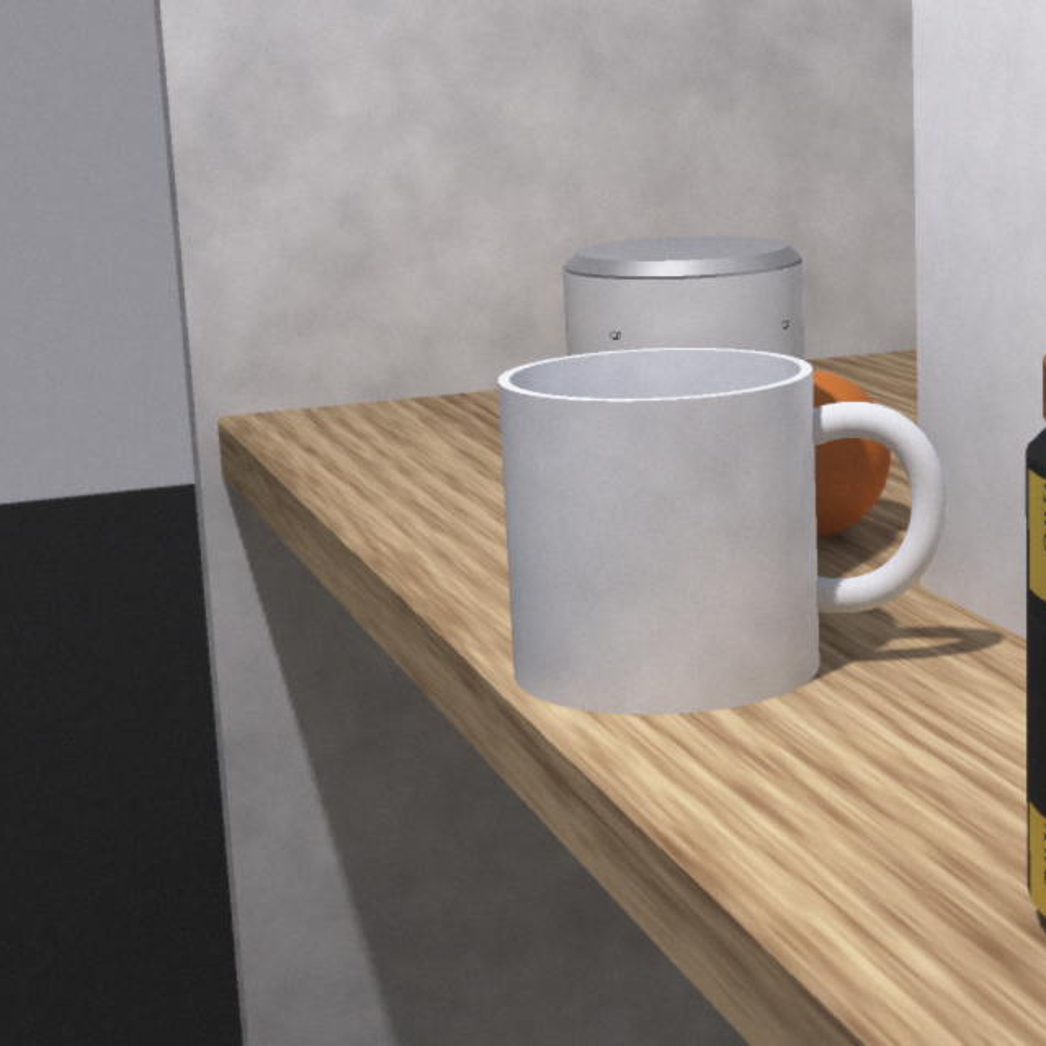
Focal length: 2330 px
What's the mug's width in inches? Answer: 4.8
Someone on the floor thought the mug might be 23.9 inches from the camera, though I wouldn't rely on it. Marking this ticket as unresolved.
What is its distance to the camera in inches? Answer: 24
